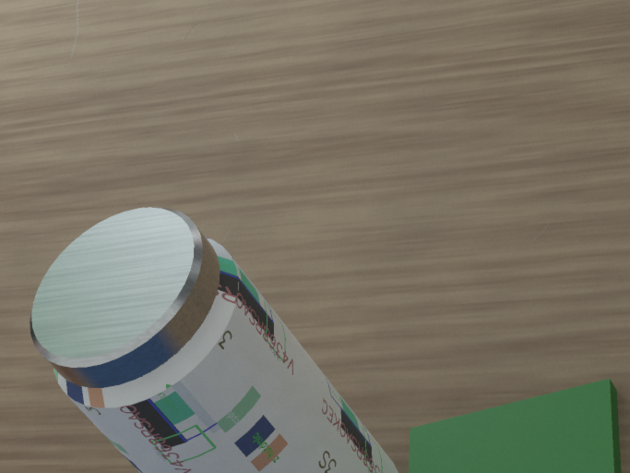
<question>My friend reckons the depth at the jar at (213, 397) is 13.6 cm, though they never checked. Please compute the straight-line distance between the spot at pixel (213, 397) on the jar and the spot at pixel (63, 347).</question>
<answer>Between the spot at pixel (213, 397) on the jar and the spot at pixel (63, 347), the distance is 4.9 cm.</answer>
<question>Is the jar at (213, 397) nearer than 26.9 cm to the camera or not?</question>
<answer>no</answer>
